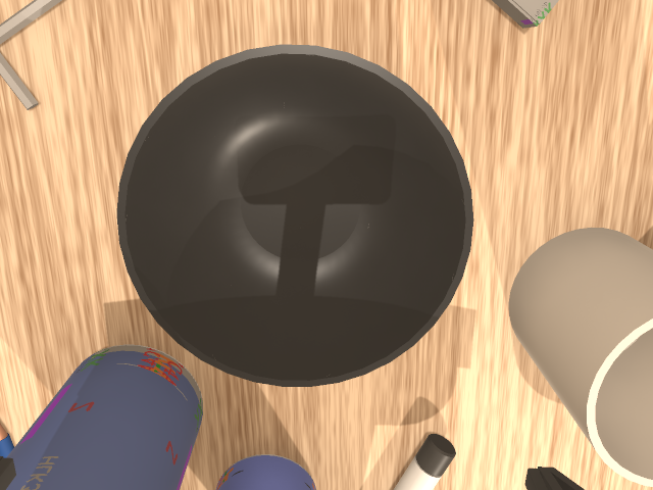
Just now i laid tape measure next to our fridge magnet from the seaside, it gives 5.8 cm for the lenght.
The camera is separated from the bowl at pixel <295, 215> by 25.9 cm.
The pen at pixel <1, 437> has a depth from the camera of 29.1 cm.
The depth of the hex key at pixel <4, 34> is 23.5 cm.
